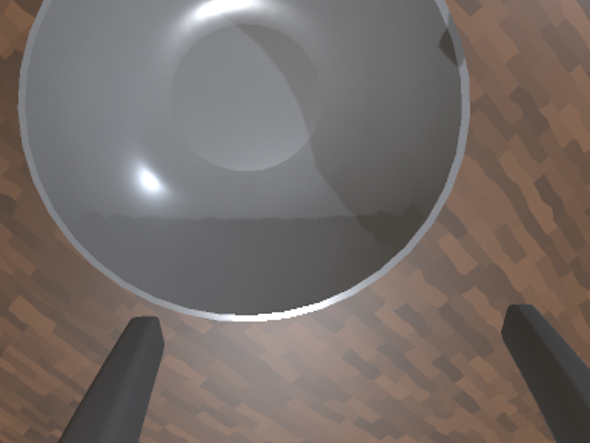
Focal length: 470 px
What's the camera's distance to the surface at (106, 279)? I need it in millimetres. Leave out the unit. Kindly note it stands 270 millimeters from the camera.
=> 270
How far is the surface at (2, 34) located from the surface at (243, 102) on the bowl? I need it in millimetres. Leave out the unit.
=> 141
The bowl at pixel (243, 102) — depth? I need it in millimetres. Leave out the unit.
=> 226
